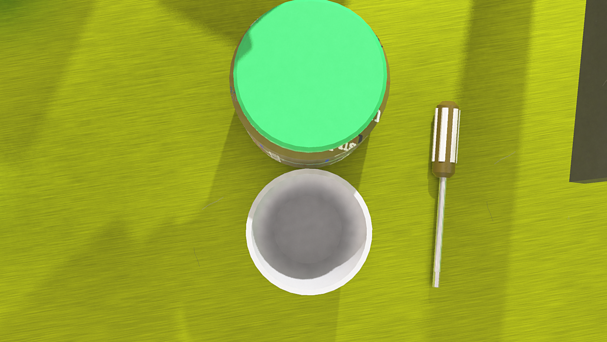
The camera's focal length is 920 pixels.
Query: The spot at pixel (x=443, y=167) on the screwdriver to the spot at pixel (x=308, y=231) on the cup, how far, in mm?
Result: 97 millimeters
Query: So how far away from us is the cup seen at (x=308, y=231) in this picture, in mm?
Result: 599 millimeters
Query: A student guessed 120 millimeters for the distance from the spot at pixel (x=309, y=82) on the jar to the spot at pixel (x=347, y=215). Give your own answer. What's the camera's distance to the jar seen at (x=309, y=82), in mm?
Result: 488 millimeters
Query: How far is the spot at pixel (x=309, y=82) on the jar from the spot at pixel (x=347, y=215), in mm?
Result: 113 millimeters
